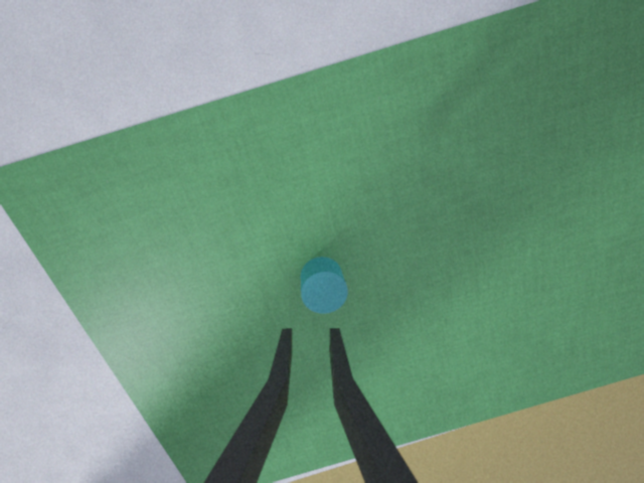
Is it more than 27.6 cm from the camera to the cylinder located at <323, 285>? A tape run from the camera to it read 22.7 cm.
No.
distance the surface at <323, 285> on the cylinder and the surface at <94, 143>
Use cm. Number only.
19
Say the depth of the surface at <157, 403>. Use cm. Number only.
28.6
